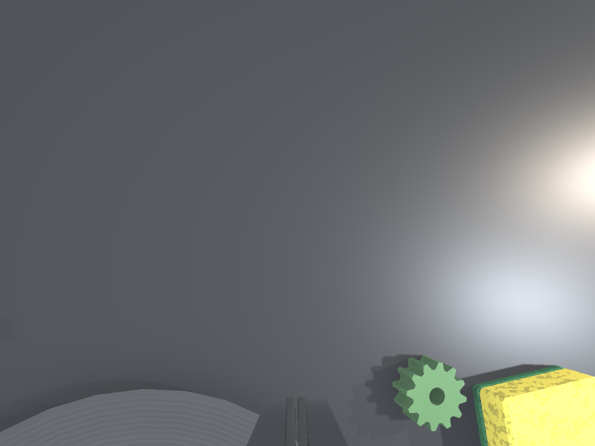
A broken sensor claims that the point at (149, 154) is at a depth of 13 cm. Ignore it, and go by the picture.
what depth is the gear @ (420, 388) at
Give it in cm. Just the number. 22.1
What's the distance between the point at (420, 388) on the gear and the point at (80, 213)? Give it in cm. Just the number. 20.3
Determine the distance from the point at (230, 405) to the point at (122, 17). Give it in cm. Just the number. 21.5
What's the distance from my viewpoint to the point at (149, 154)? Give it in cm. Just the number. 22
